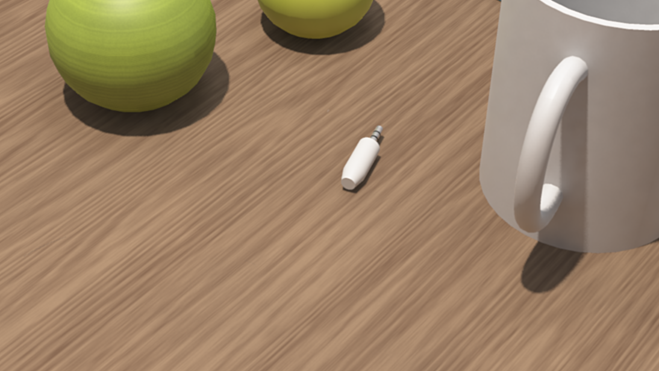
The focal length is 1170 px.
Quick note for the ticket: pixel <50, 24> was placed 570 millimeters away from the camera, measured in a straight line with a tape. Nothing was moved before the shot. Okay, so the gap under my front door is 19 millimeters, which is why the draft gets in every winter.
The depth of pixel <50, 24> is 570 millimeters.
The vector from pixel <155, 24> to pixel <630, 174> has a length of 229 millimeters.
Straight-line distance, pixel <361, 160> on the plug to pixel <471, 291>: 89 millimeters.
